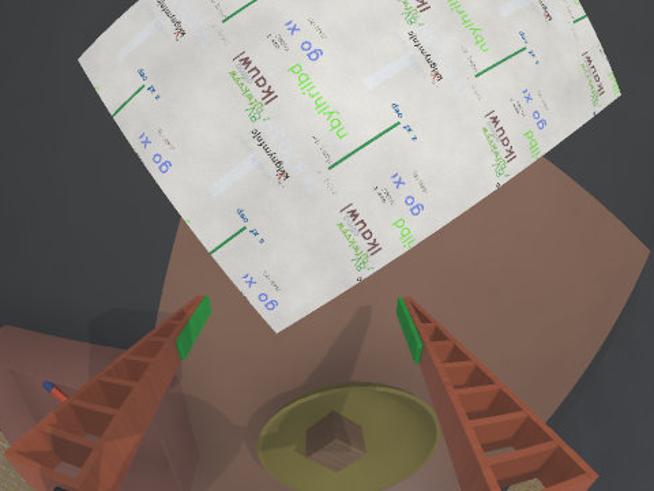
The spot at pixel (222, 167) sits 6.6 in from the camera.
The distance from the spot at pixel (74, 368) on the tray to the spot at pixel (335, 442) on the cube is 7 in.
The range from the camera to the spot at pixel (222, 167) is 6.6 in.
